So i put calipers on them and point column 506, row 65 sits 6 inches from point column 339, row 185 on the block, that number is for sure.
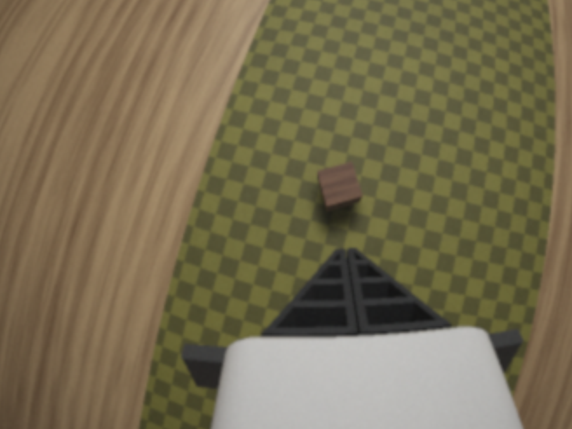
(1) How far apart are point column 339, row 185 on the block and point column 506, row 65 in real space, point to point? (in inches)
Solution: 6 inches
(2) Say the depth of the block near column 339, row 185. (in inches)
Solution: ~7 inches
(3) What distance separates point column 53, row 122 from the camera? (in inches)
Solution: ~9 inches
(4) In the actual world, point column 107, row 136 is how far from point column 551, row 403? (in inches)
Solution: ~14 inches
